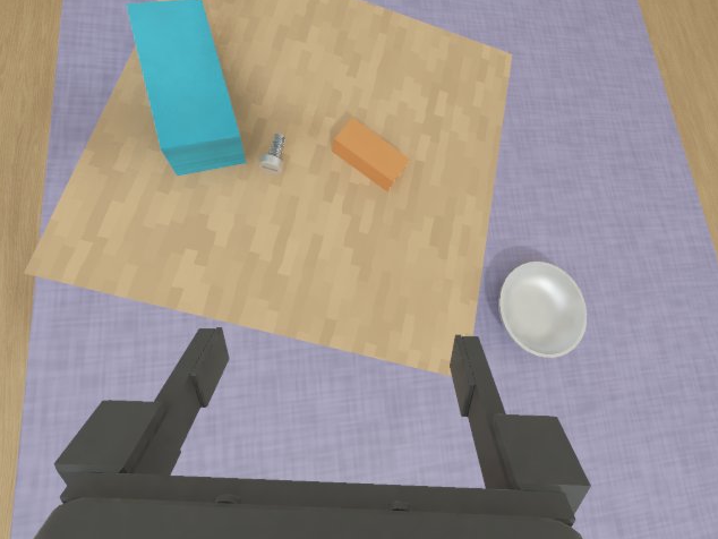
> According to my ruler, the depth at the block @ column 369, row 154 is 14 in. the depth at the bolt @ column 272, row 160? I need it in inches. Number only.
13
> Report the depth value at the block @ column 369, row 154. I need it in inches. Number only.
14
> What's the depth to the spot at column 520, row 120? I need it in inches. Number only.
17
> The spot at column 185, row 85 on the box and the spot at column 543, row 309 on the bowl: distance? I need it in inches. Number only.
15
